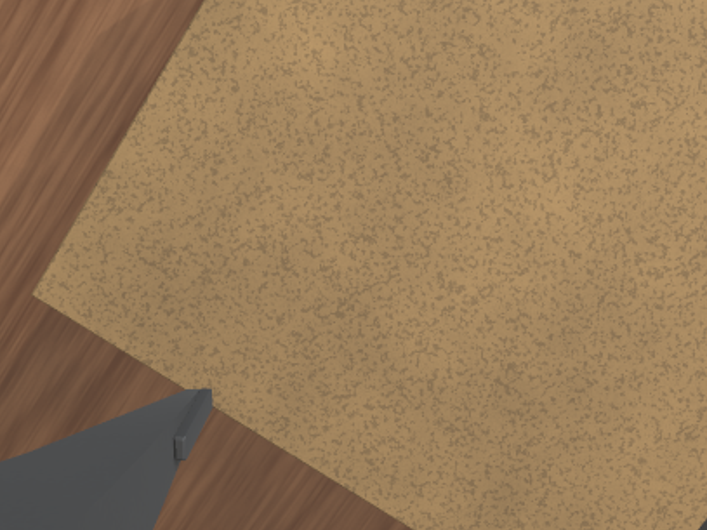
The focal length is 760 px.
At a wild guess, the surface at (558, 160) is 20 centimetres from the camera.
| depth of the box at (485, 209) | 24.5 centimetres. |
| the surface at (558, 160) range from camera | 24.1 centimetres. |
